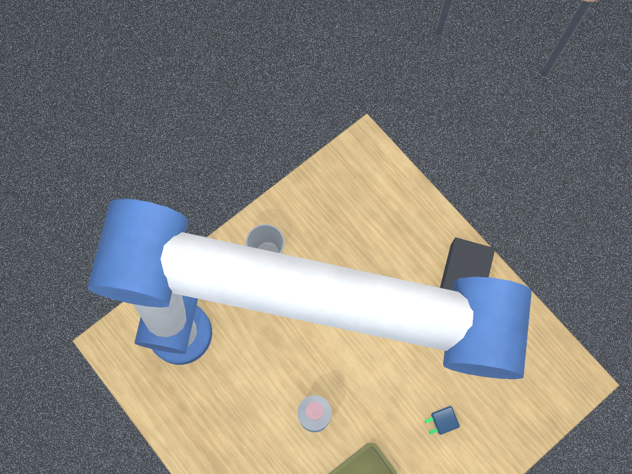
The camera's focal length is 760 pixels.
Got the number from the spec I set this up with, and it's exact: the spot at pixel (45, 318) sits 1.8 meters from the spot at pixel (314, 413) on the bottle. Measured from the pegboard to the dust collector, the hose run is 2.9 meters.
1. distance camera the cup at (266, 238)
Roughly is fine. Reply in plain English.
The cup at (266, 238) sits 2.1 meters from the camera.
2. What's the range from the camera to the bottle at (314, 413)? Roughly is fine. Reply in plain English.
In camera coordinates, the bottle at (314, 413) has a depth of 1.8 meters.
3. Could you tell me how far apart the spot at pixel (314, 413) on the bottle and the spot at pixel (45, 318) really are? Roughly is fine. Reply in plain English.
The segment joining the spot at pixel (314, 413) on the bottle and the spot at pixel (45, 318) has a length of 1.8 meters.
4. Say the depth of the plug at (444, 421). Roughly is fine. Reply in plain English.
The distance from the camera to the plug at (444, 421) is 2 meters.
